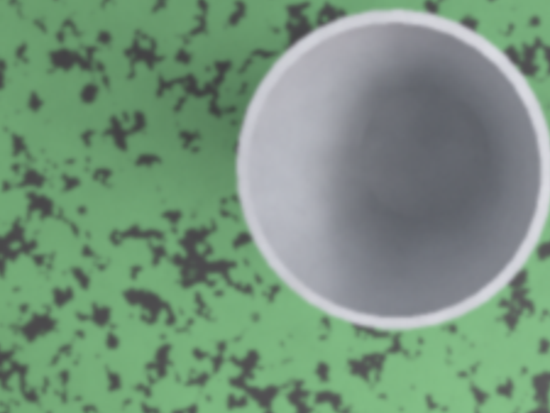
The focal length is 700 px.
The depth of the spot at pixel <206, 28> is 0.308 m.
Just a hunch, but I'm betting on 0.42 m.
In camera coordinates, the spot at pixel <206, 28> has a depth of 0.308 m.
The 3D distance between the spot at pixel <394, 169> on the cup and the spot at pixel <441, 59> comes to 0.079 m.
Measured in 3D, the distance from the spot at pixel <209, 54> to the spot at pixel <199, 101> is 0.02 m.
